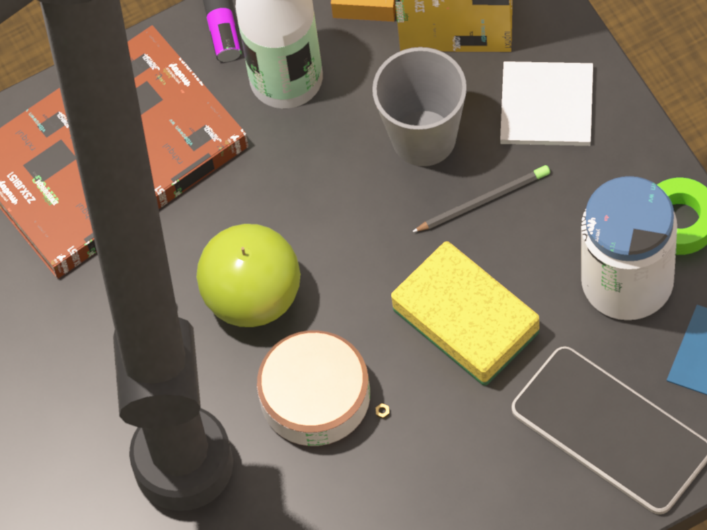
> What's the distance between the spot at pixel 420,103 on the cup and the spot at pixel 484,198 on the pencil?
0.1 m
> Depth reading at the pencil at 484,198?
2.51 m
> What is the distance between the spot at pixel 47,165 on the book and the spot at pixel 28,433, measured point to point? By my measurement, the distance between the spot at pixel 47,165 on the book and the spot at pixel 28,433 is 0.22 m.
0.22 m
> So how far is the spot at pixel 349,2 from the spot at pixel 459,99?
0.15 m
